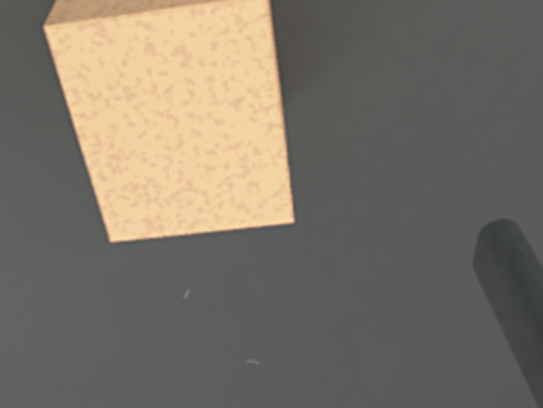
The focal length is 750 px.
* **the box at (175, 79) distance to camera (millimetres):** 178
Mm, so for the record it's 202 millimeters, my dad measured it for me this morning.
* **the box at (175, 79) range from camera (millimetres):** 202
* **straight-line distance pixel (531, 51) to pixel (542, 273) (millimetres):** 193
